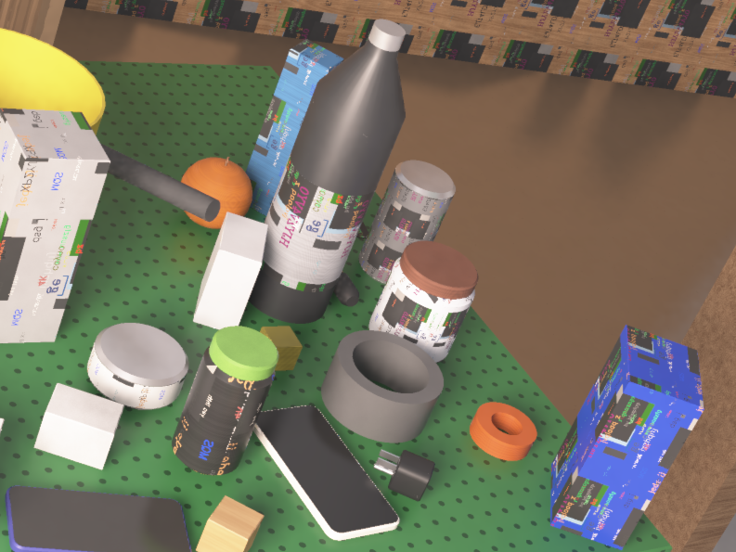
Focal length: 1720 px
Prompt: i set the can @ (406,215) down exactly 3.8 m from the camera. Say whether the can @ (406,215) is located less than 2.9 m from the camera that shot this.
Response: no

